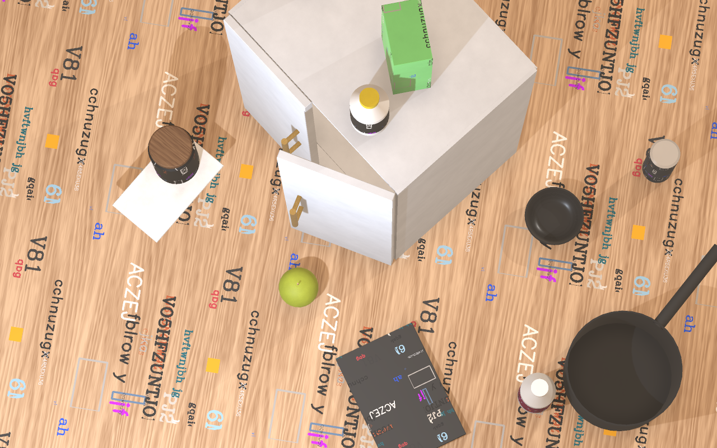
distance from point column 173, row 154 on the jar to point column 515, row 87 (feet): 2
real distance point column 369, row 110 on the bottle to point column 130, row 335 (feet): 3
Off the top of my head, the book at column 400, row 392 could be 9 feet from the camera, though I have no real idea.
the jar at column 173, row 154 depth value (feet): 14
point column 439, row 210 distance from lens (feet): 14
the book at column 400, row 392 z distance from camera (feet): 14
